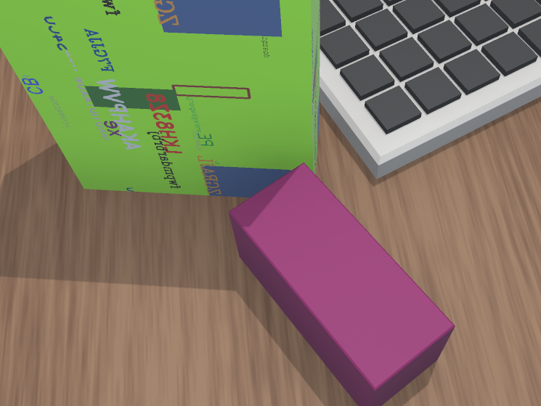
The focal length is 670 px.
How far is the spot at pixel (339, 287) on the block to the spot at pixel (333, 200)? 31 millimeters.
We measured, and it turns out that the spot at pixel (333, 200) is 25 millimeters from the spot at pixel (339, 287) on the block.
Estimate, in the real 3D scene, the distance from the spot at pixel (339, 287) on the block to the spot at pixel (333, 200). 25 millimeters.
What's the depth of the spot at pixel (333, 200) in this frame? 178 millimeters.
